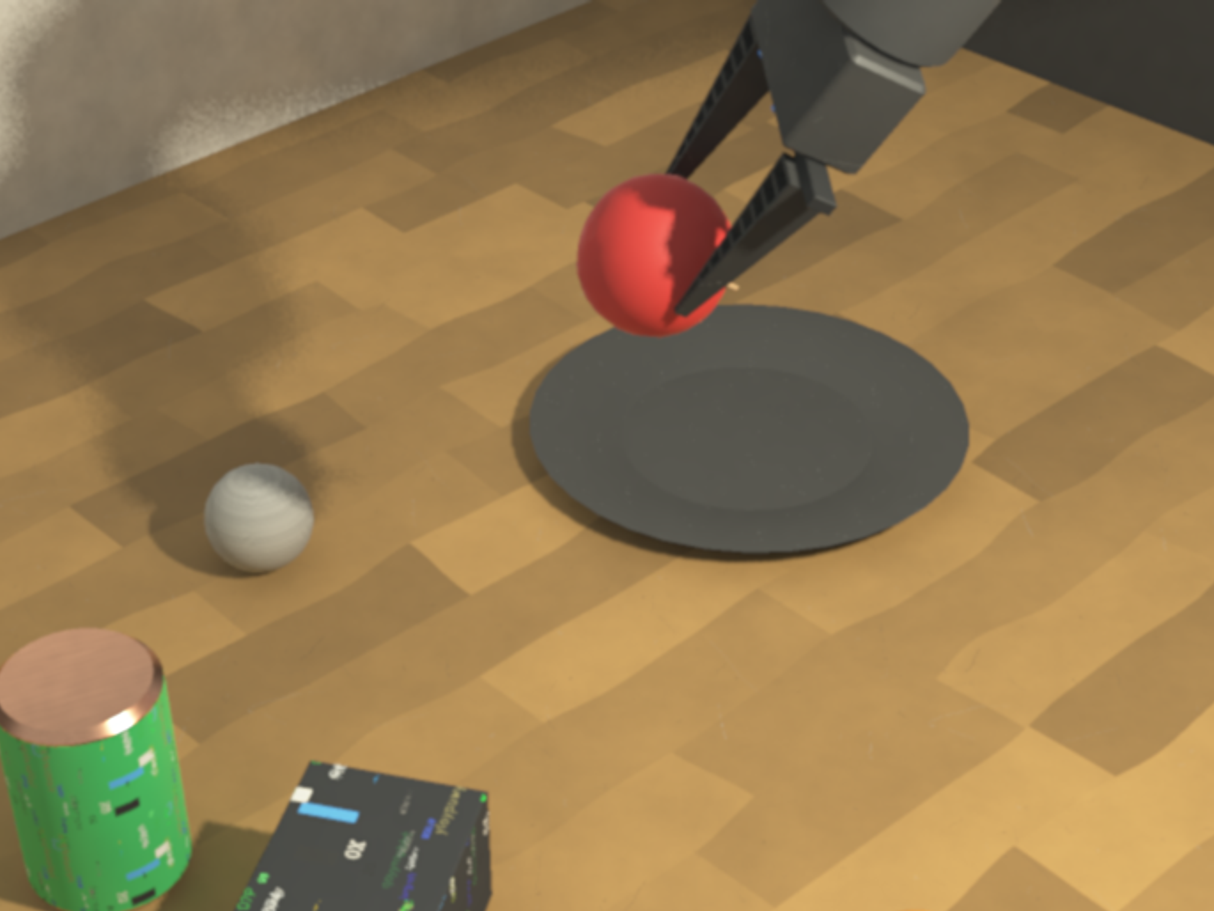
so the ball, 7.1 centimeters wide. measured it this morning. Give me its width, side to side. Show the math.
Real size = 7.1 cm (your figure)
Answer: 7.1 cm
